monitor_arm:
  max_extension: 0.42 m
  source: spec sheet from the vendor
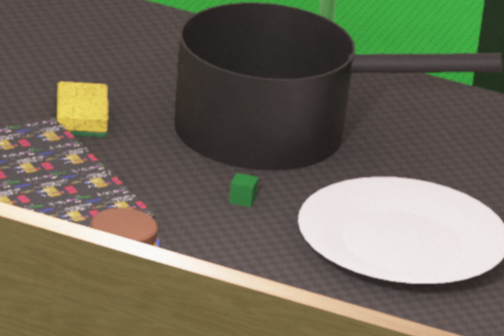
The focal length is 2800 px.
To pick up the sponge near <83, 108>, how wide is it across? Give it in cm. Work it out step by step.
Distance from the camera ~ 317.3 cm
Edges: (58, 108), (106, 110)
Size in pixels = sqrt((106 - 58)**2 + (110 - 108)**2) = 48 px
Real size = distance from the camera * size in pixels / focal length = 317.3 * 48 / 2800 = 5.4 cm
